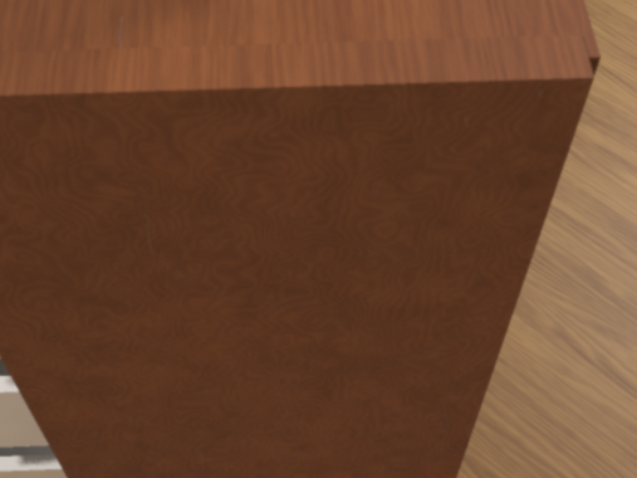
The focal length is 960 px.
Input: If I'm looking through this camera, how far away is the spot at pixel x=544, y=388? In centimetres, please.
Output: Approx. 60.5 cm
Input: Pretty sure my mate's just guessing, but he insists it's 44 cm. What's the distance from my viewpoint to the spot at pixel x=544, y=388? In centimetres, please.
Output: Approx. 60.5 cm
